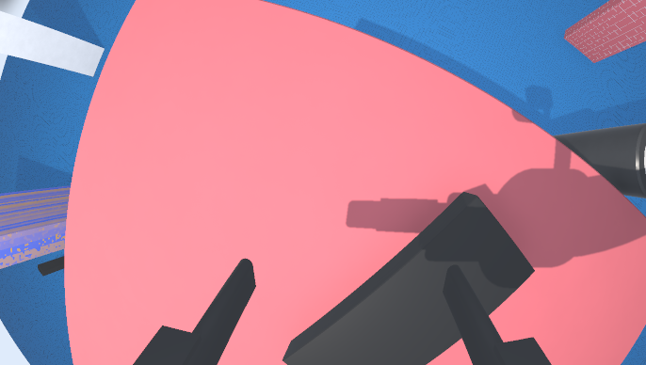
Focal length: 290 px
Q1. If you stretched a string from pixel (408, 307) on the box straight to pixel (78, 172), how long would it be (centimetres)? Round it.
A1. 43

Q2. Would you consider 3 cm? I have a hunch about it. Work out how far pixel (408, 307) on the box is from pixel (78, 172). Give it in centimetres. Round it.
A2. 43

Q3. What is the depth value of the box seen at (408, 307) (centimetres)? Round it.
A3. 20

